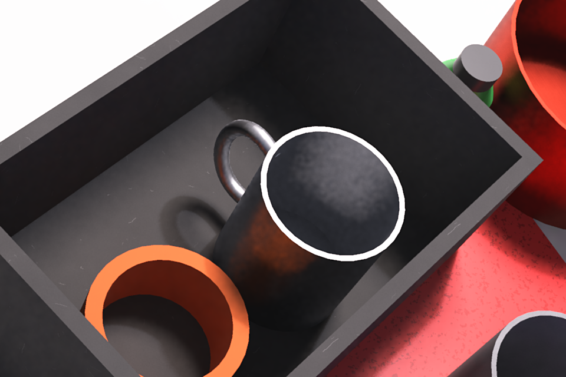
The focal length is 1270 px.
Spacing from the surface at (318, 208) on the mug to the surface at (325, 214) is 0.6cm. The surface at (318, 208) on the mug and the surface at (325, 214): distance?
0.6cm
